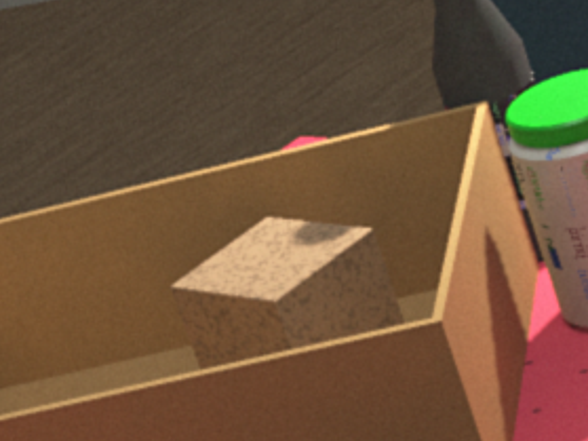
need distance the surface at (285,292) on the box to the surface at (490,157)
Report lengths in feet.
roughly 0.5 ft
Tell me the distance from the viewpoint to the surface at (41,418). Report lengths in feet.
roughly 5.6 ft
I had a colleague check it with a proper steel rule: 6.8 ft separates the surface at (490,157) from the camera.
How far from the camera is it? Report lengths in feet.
6.8 ft
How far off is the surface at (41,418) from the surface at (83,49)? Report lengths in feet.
roughly 14.7 ft
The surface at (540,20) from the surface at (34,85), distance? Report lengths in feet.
roughly 12.2 ft
